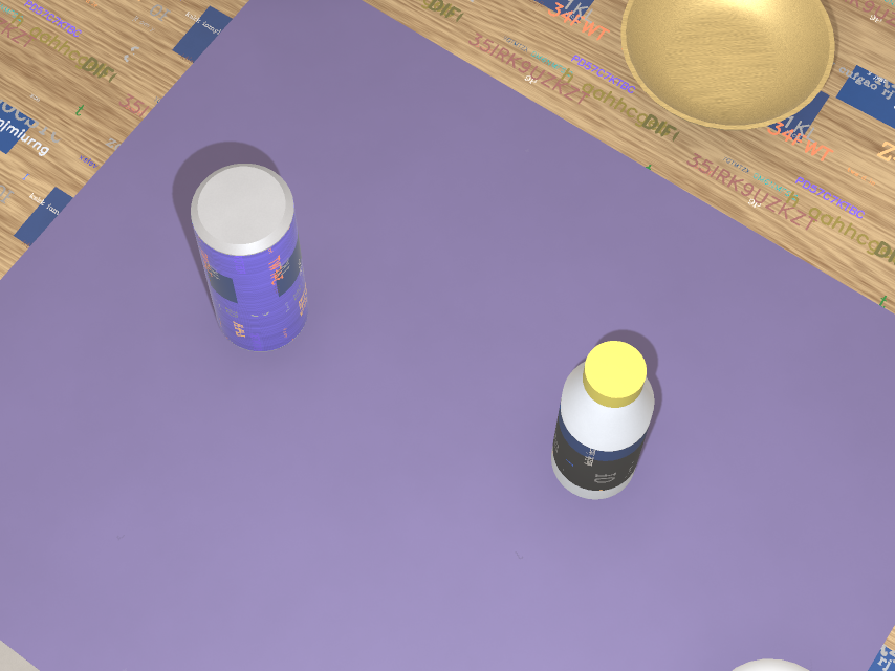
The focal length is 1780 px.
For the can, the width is 2 in.
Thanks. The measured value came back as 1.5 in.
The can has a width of 1.5 in.
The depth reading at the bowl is 32.1 in.
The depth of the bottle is 25.8 in.
